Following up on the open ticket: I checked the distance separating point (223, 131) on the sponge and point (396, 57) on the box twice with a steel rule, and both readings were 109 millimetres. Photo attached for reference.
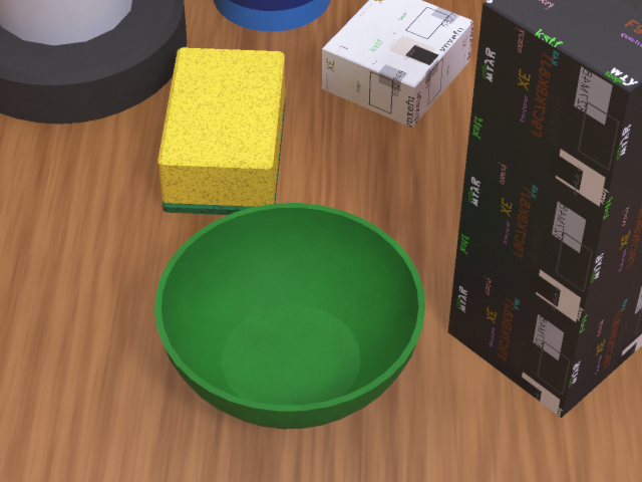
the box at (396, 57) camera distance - 798 millimetres.
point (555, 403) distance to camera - 676 millimetres.
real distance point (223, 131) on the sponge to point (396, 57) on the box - 109 millimetres.
